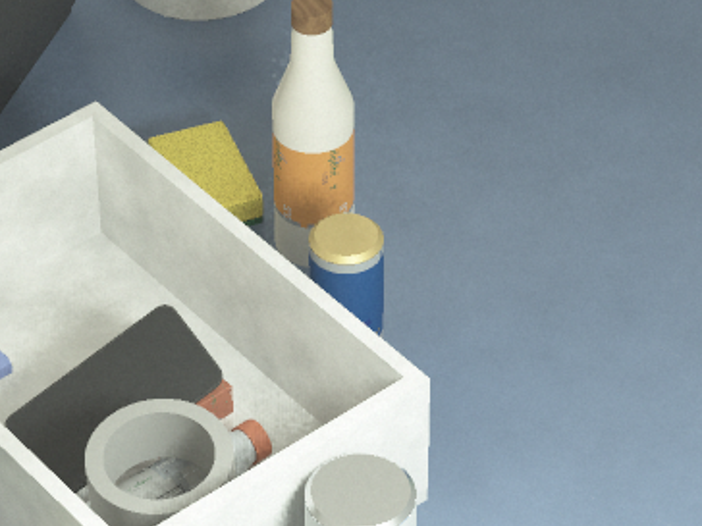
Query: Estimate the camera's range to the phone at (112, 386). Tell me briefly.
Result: I'd estimate 2.27m.
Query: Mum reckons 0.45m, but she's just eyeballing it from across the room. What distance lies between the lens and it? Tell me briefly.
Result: 2.27m or so.
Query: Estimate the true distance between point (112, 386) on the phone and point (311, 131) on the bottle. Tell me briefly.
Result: Around 0.24m.
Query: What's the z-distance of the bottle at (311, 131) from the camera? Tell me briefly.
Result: Its depth is about 2.35m.
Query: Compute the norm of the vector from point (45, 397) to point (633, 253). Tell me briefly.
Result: approx 0.48m
